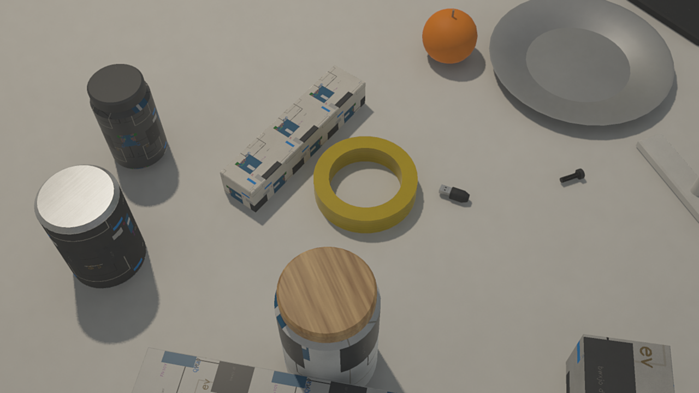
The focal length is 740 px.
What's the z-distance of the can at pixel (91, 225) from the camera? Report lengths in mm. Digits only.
634
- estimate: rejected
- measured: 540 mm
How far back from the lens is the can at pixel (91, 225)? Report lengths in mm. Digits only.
540
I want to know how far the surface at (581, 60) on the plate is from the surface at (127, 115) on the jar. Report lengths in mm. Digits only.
449
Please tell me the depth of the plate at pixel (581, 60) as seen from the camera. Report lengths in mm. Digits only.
753
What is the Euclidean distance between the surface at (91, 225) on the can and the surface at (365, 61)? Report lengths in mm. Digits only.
339
